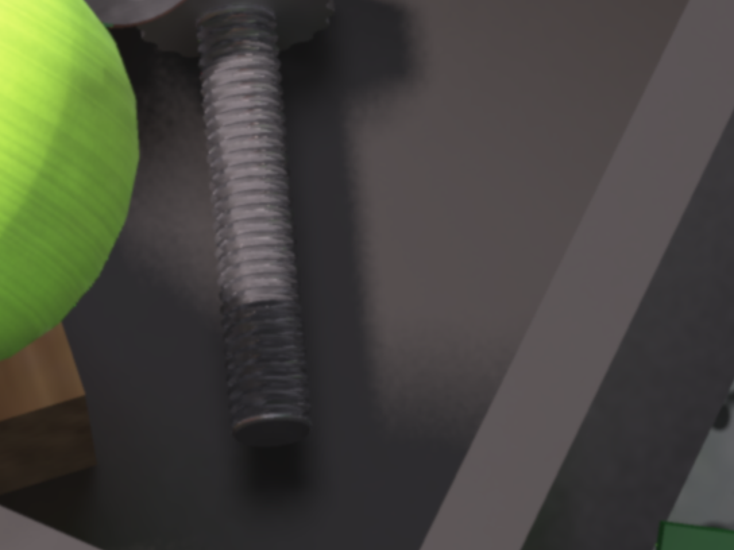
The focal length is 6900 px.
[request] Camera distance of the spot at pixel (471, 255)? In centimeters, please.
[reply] ~100.7 centimetres
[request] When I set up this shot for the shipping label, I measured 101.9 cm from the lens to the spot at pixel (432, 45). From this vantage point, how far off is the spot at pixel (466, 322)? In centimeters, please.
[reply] ~100.3 centimetres
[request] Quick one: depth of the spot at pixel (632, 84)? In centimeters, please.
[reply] ~101.6 centimetres
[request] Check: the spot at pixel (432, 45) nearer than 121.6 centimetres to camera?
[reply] Yep
